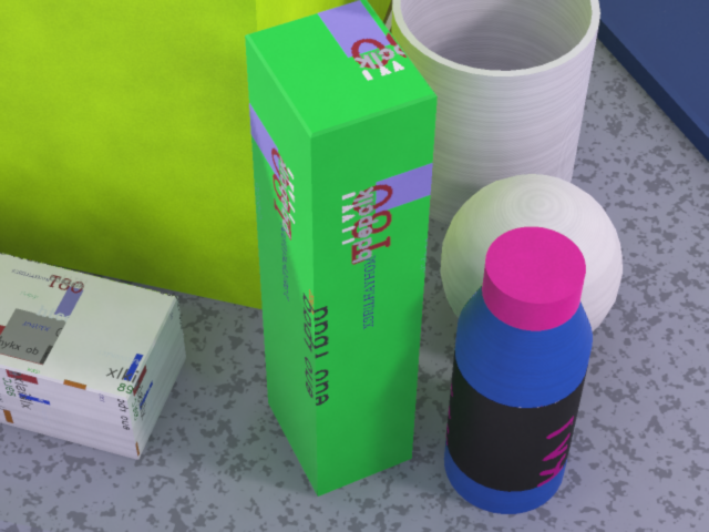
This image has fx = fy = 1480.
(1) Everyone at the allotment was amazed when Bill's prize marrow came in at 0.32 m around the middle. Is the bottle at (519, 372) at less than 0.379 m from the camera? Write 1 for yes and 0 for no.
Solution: 0
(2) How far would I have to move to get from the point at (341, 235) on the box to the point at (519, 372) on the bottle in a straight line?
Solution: 0.077 m
